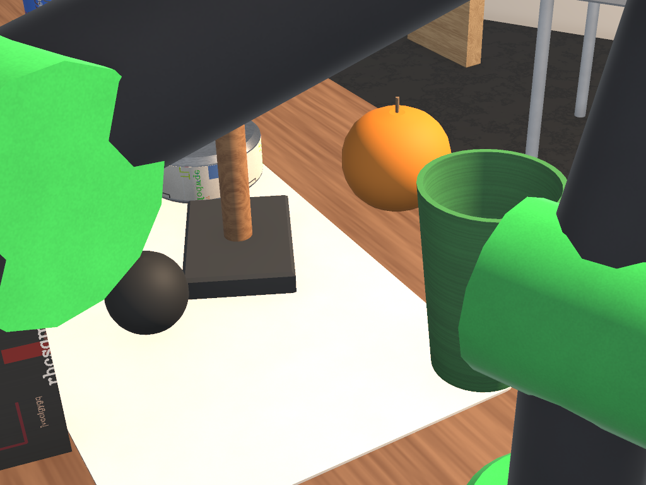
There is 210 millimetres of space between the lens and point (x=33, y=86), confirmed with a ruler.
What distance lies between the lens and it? 210 millimetres
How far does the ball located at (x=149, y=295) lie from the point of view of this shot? 509 millimetres
